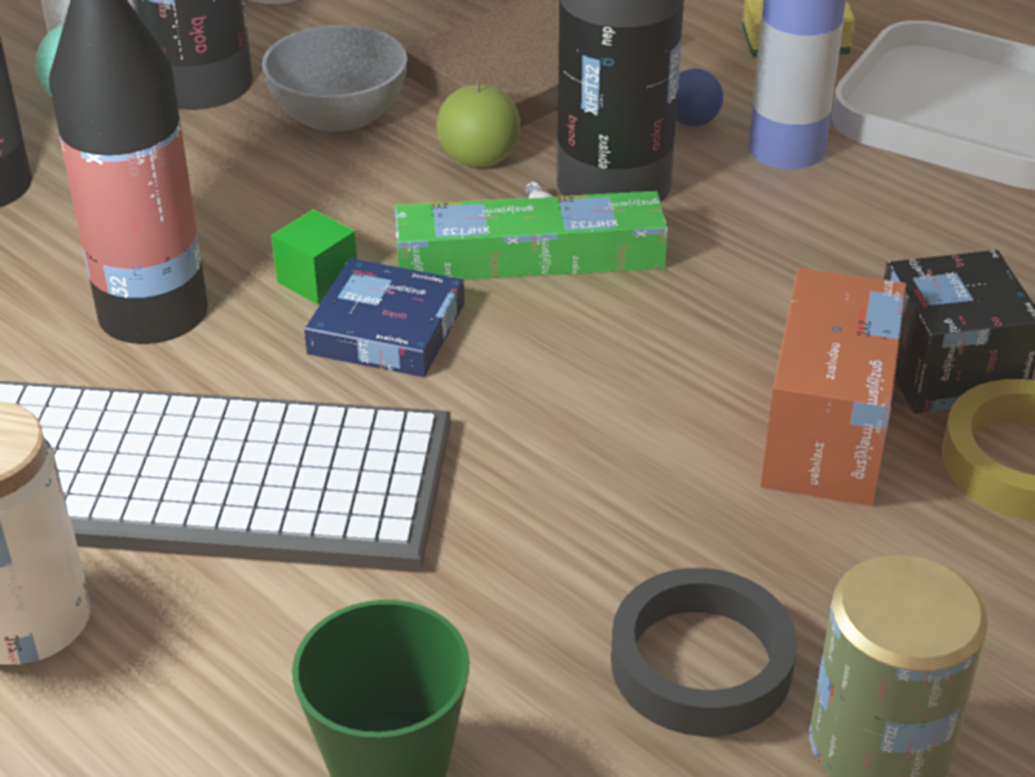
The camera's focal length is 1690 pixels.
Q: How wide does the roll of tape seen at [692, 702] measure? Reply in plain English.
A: For the roll of tape seen at [692, 702], the width is 0.098 m.
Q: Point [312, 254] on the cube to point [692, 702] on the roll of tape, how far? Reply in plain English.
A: The distance from point [312, 254] on the cube to point [692, 702] on the roll of tape is 0.439 m.
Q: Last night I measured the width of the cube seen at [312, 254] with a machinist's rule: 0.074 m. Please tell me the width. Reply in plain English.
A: For the cube seen at [312, 254], the width is 0.074 m.
